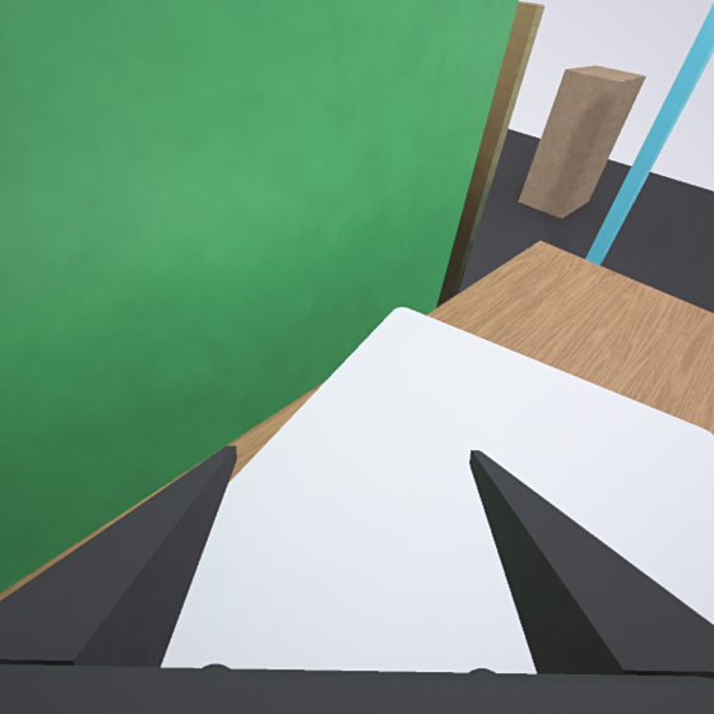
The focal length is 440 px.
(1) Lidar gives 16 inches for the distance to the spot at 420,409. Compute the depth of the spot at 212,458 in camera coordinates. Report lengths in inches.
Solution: 4.8 inches.
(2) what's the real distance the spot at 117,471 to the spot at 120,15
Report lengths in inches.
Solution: 16.8 inches.
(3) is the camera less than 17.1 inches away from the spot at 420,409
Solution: Yes.
